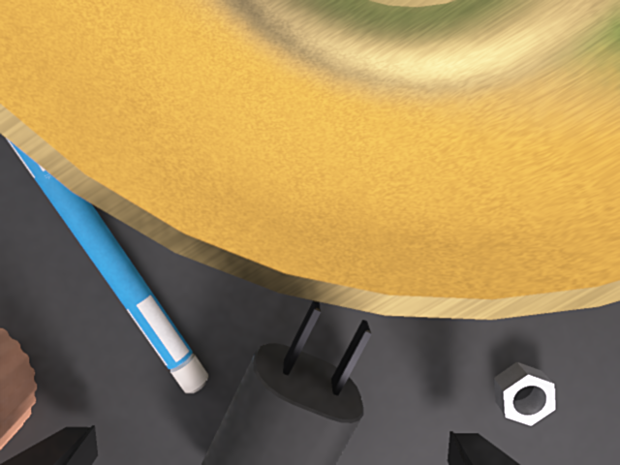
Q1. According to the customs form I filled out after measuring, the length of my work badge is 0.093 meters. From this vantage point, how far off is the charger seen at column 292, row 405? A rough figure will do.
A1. Approximately 0.1 meters.

